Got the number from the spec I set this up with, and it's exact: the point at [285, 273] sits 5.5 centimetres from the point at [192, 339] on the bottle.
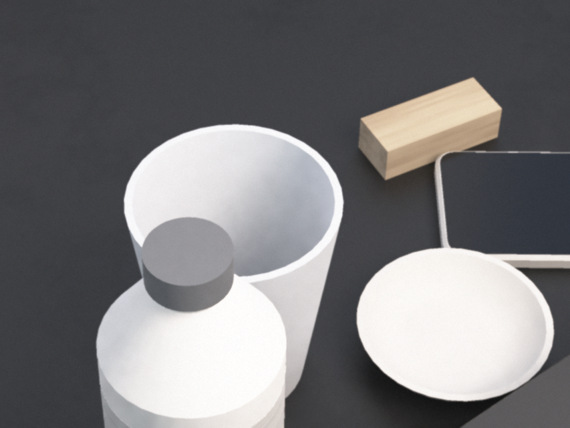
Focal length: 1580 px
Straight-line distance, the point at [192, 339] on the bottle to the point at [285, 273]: 5.5 centimetres.
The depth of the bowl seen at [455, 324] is 53.3 centimetres.
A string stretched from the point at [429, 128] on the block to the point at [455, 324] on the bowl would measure 8.5 centimetres.
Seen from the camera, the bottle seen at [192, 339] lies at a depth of 40.2 centimetres.
